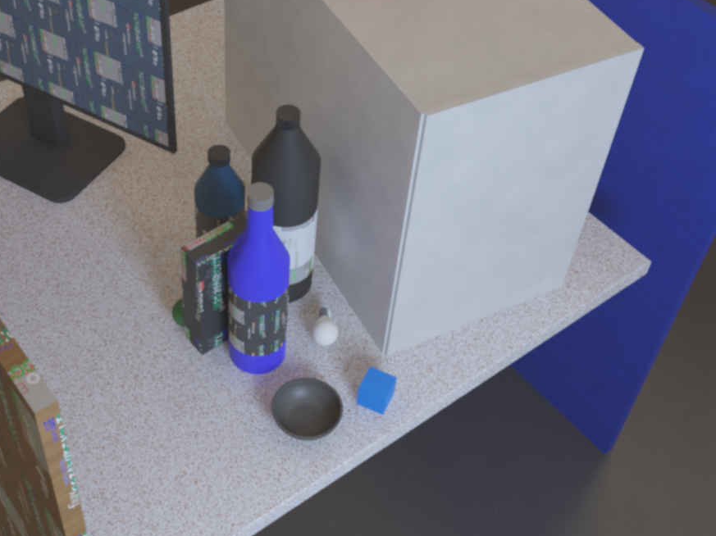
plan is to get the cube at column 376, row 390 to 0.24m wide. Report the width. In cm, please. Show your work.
Distance ≈ 133.3 cm
Edge pixels: (361, 384), (391, 396)
Size in pixels = √((391 − 361)² + (396 − 384)²) = 32 px
Focal length ≈ 1060 px
True size = distance × size in pixels ÷ focal length = 133.3 × 32 ÷ 1060 = 4.0 cm
